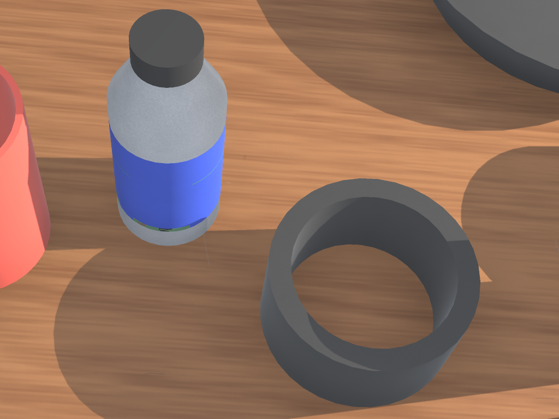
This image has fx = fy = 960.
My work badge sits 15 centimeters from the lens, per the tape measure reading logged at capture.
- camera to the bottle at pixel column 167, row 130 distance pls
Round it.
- about 40 centimeters
